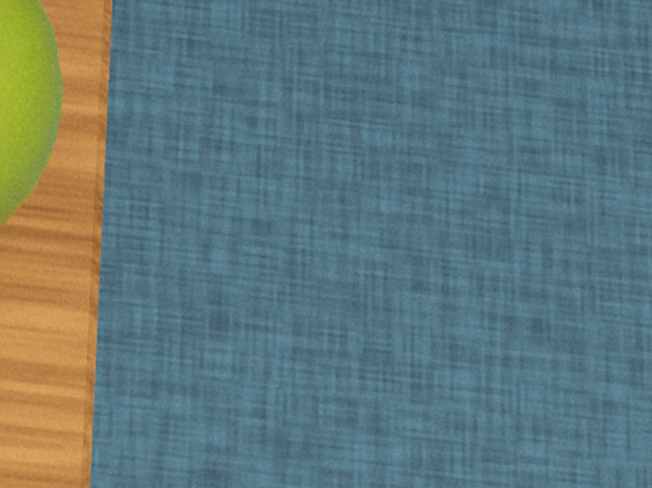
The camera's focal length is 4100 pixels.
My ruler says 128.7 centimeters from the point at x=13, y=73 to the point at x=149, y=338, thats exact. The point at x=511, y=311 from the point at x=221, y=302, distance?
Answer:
15.8 centimeters
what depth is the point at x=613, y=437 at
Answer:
218.1 centimeters
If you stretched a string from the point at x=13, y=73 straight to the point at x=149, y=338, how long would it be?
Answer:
128.7 centimeters
